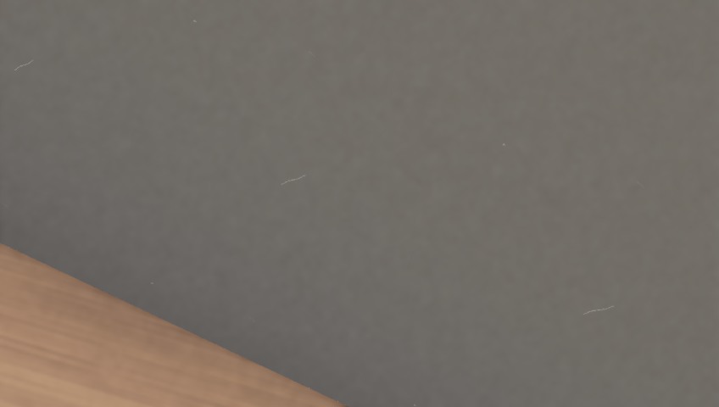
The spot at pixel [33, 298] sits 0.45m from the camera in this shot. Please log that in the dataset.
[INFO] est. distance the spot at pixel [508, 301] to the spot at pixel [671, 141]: 0.083m
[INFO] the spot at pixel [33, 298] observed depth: 0.45m
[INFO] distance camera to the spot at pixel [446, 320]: 0.402m
